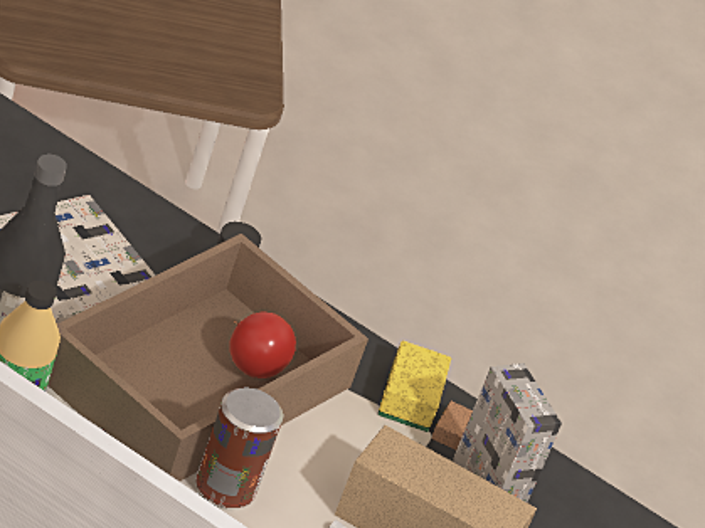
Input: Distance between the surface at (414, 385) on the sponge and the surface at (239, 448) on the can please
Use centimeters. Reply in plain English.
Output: Between the surface at (414, 385) on the sponge and the surface at (239, 448) on the can, the distance is 30 cm.
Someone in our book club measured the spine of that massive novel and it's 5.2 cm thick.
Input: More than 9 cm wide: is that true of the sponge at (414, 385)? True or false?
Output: False
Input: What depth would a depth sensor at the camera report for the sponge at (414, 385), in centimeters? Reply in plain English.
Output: The depth of the sponge at (414, 385) is 360 cm.
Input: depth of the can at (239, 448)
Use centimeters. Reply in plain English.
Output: Seen from the camera, the can at (239, 448) lies at a depth of 339 cm.
